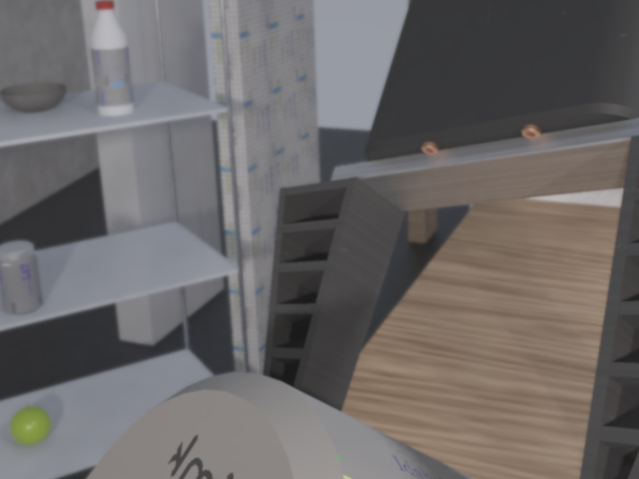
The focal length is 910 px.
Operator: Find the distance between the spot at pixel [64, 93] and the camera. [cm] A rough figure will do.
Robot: 155
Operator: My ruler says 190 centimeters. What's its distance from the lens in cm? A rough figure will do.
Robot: 190
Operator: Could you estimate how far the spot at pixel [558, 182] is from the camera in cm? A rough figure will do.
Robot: 30
